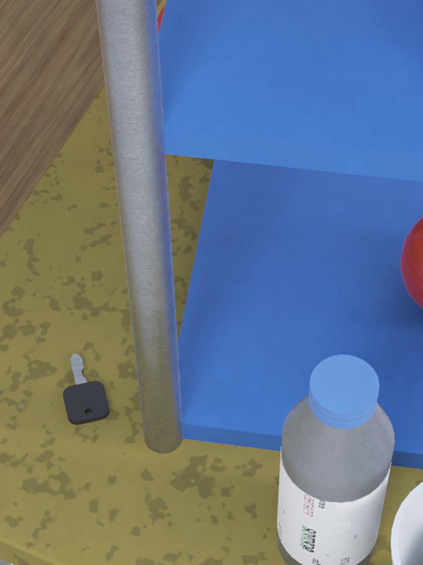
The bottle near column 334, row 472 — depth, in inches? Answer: 24.8 in.
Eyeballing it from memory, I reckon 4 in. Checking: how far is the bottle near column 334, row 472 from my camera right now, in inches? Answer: 24.8 in.
